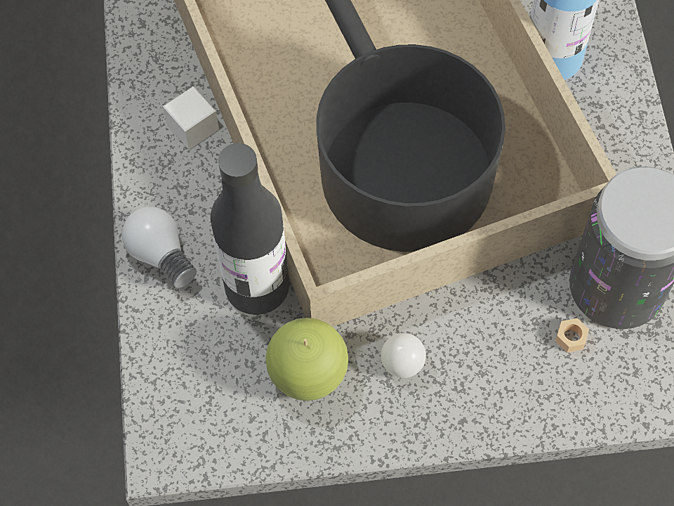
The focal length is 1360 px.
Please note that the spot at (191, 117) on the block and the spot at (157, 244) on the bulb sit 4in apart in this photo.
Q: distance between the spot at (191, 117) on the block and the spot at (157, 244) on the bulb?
4in

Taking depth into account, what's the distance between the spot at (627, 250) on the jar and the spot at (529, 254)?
about 5in

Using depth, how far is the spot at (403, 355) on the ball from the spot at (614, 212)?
about 6in

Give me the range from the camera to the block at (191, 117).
about 37in

